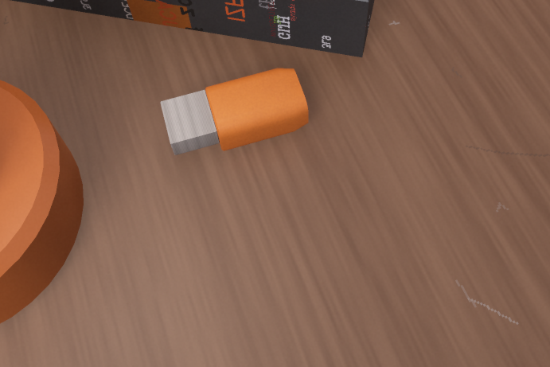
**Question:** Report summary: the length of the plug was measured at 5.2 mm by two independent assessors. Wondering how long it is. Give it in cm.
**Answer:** Roughly 5.2 centimetres. The 5.2 mm figure must have the wrong number or unit.

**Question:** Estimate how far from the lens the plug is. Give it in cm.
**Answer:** 24.1 centimetres.

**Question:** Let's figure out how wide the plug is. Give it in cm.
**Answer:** 2.4 centimetres.

